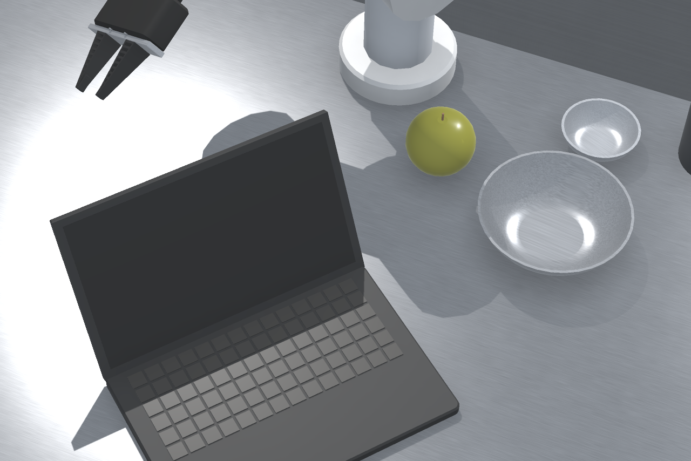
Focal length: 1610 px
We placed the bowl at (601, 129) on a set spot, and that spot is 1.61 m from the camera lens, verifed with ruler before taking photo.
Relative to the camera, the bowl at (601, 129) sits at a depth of 1.61 m.
